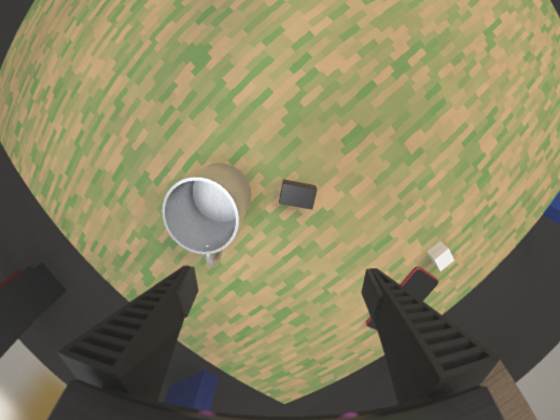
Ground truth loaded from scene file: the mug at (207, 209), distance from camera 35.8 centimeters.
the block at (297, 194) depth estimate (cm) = 32.6
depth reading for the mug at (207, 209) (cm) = 35.8
